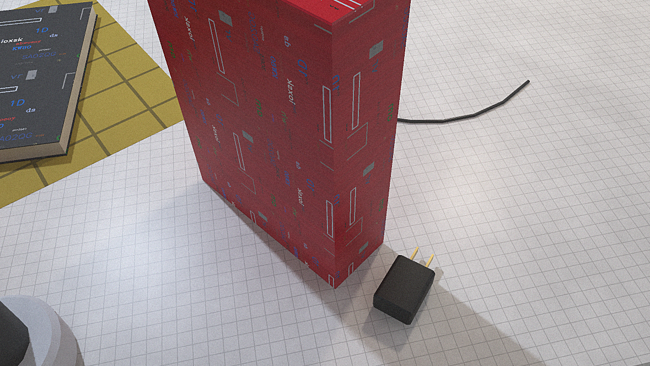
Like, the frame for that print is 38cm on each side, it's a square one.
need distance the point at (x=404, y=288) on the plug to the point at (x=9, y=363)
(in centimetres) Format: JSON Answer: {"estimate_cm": 25.4}
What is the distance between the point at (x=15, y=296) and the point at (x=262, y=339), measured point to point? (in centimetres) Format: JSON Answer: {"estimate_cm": 16.9}
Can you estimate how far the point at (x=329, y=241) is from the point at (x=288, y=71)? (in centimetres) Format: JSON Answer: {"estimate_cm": 12.9}
